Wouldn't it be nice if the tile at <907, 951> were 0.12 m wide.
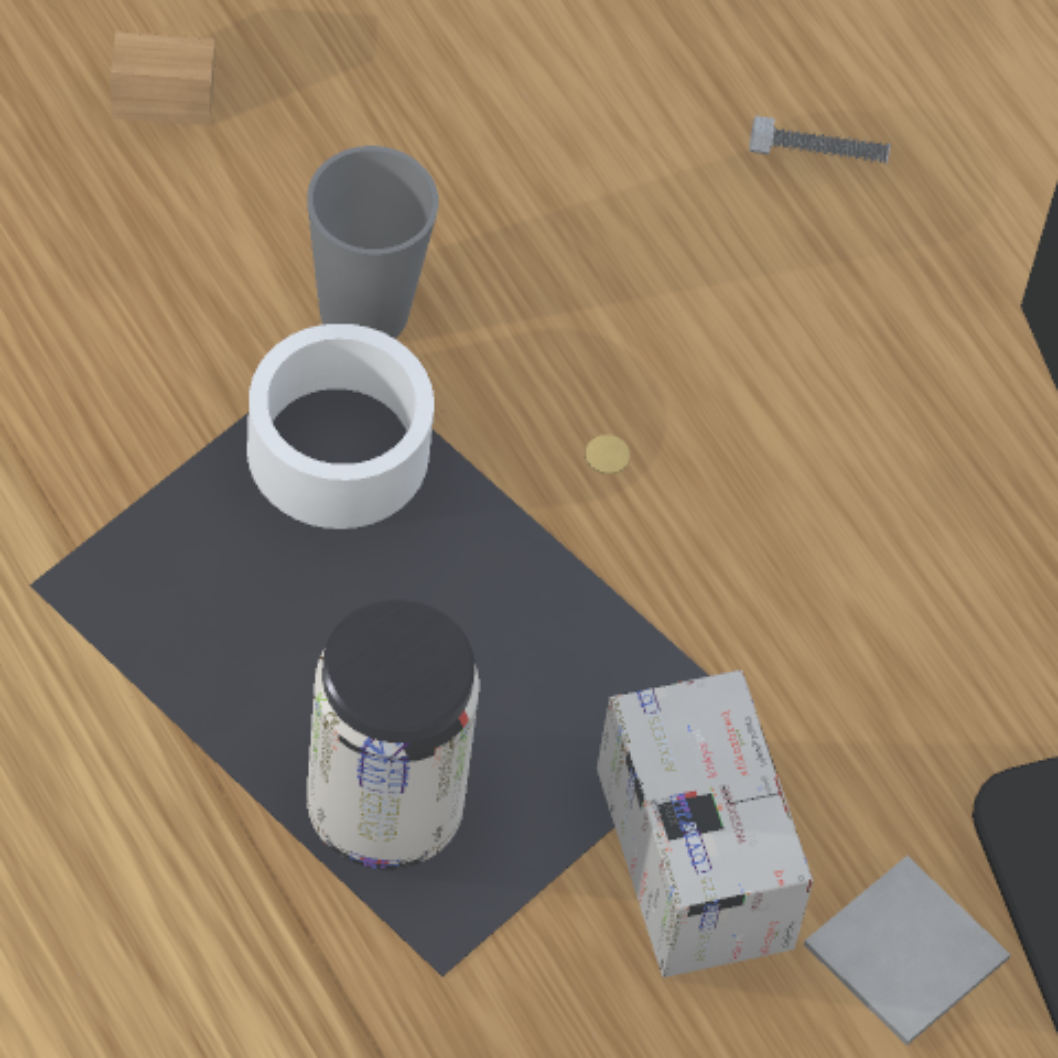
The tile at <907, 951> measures 0.07 m across.
